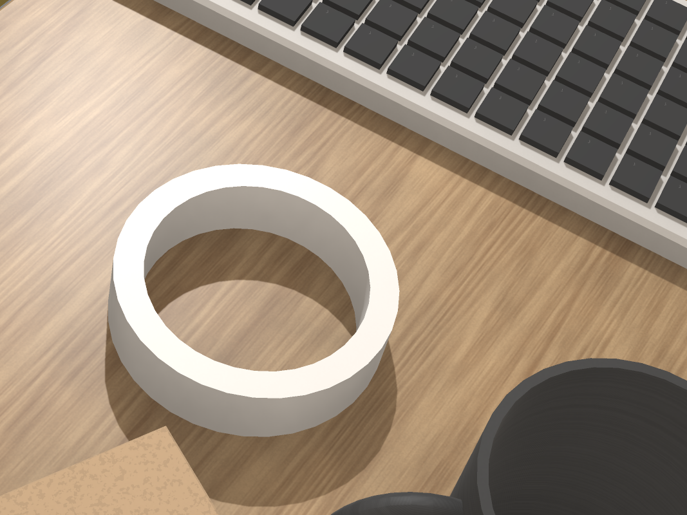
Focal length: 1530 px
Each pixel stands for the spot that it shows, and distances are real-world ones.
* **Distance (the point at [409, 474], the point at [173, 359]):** 8.7 cm
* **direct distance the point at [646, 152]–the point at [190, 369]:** 21 cm
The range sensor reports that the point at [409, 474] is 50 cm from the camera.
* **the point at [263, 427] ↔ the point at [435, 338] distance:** 7.6 cm
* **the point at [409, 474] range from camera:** 50 cm
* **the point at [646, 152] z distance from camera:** 58.6 cm
